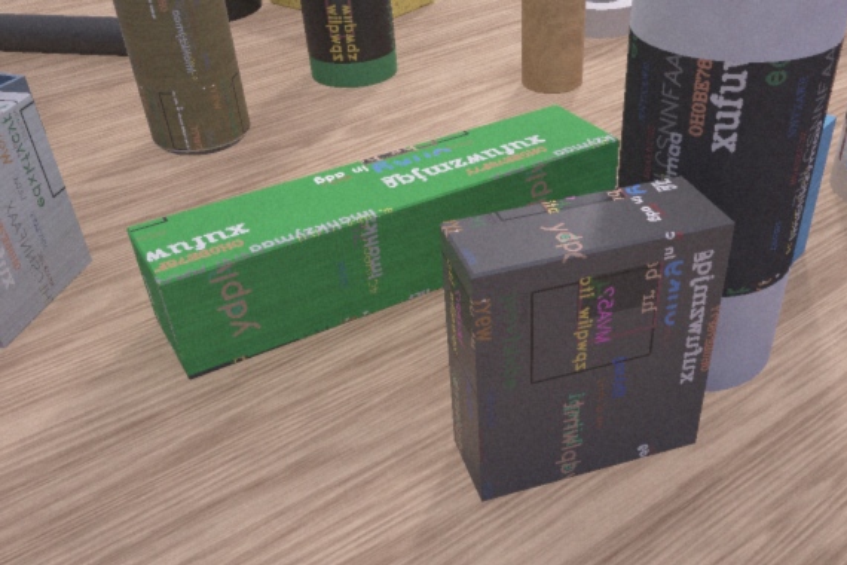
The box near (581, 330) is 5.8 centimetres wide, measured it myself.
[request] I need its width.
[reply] 5.8 centimetres.
